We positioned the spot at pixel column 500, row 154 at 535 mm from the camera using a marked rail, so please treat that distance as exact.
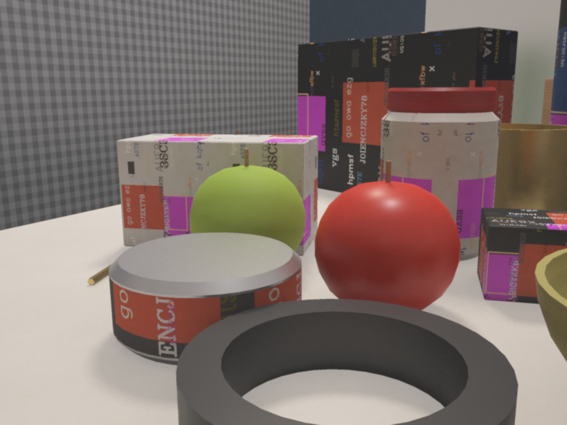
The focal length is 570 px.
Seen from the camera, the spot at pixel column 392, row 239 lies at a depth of 319 mm.
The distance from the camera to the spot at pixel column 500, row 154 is 535 mm.
